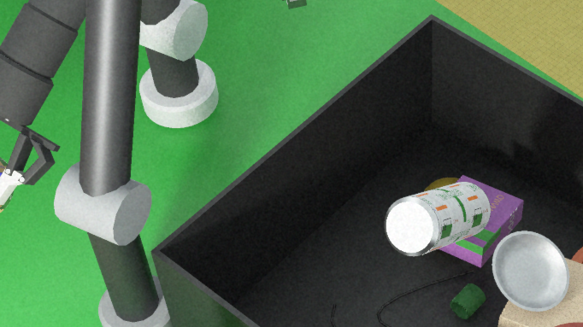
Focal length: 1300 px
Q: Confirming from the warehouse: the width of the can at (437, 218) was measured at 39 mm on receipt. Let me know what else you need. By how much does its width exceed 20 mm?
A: 19 mm
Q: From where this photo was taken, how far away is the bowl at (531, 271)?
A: 949 mm
